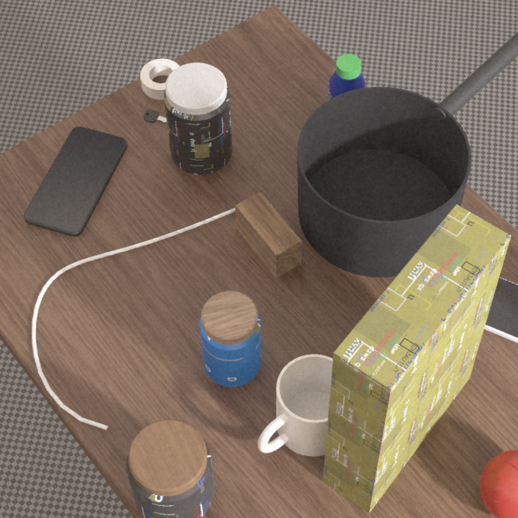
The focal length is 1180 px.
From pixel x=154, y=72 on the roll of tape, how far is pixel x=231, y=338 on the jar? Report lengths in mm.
Straight-line distance, pixel x=154, y=72 on the roll of tape to pixel x=231, y=338 on the jar: 483 mm.

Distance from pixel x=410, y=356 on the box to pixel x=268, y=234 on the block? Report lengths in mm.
Measured in 3D, the distance from pixel x=268, y=234 on the block to pixel x=410, y=356 on the box is 392 mm.

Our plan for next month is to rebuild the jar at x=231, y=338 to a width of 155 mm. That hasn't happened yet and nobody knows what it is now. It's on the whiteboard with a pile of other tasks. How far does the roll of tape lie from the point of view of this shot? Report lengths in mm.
Seen from the camera, the roll of tape lies at a depth of 1550 mm.

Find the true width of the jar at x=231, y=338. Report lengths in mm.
The physical width of the jar at x=231, y=338 comes out to 62 mm.

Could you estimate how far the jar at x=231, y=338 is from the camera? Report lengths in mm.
The z-distance from the camera to the jar at x=231, y=338 is 1217 mm.

